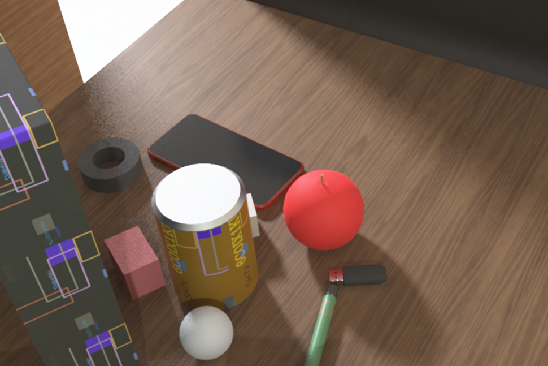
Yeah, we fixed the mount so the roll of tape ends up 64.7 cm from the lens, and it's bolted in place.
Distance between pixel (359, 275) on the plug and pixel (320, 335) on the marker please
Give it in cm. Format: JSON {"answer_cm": 5.7}
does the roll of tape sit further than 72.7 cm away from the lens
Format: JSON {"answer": false}
